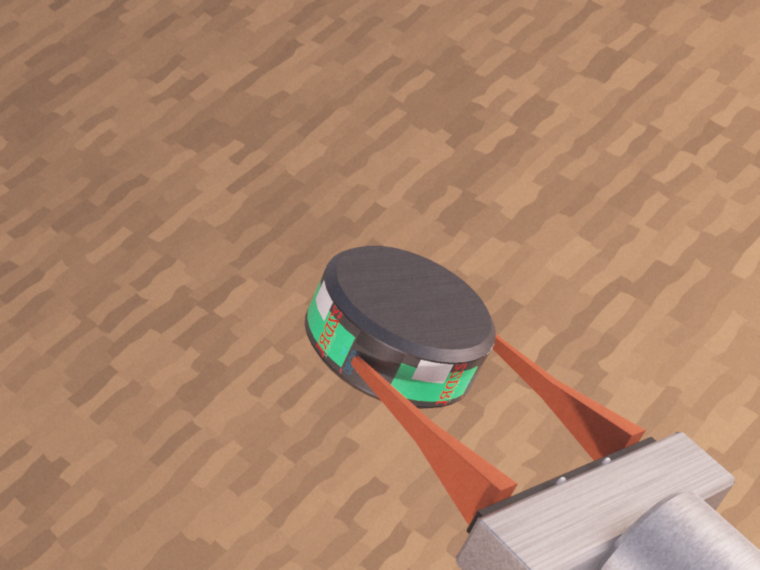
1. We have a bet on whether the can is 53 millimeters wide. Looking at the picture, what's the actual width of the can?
roughly 82 millimeters
